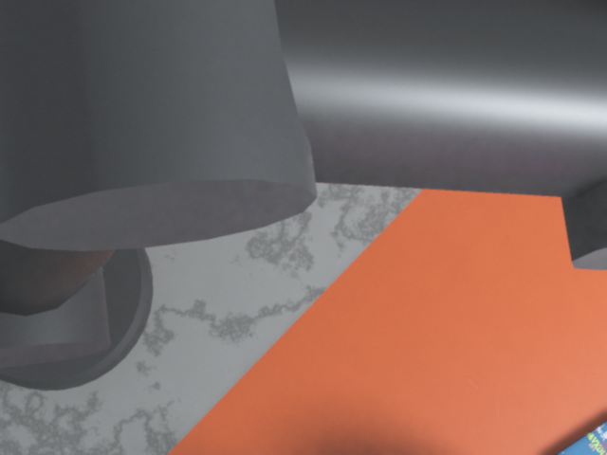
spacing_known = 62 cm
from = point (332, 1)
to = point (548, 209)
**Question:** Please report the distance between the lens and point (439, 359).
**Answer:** 108.8 cm

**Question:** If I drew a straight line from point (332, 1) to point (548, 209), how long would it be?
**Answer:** 62 cm

